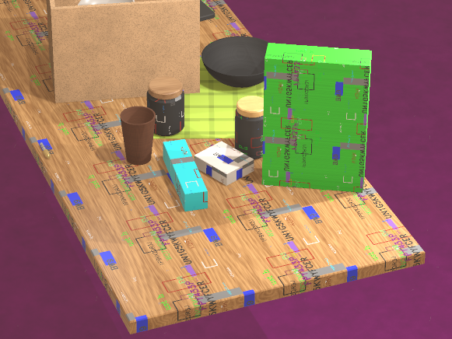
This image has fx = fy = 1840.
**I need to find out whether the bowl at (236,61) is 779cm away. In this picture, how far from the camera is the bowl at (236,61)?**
393cm.

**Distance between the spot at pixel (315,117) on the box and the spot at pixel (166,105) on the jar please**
35cm.

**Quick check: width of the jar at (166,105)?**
7cm.

